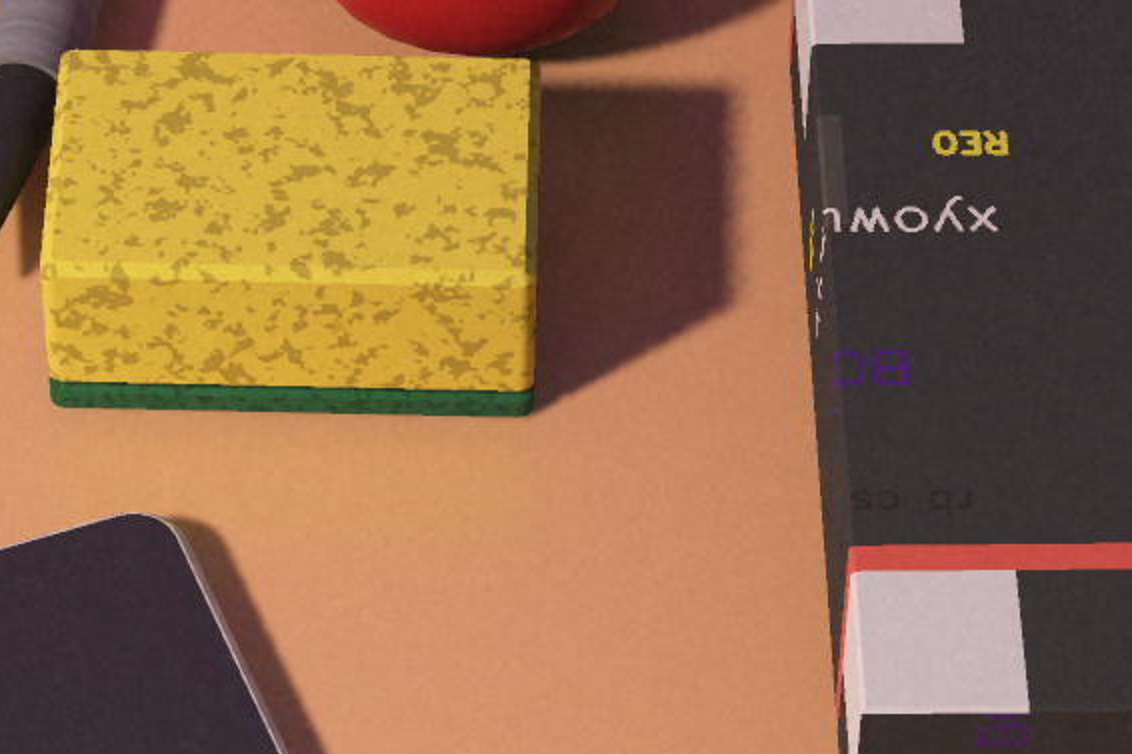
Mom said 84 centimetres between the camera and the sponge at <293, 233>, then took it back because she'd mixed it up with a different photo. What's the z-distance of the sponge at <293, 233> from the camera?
Maybe 100.8 centimetres.

